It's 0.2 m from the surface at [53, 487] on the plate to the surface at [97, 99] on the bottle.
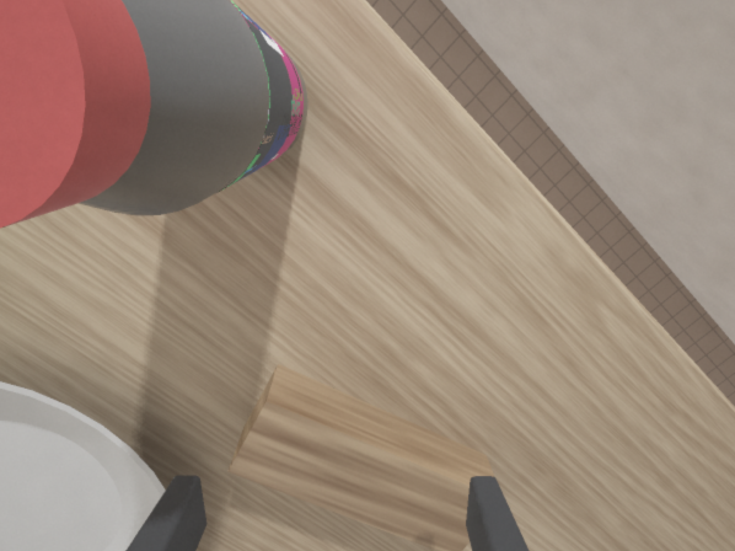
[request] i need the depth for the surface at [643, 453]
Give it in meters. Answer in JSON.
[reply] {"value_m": 0.183}
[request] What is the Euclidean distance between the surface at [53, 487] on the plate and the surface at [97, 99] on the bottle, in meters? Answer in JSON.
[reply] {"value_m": 0.2}
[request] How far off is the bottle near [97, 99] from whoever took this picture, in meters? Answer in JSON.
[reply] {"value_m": 0.035}
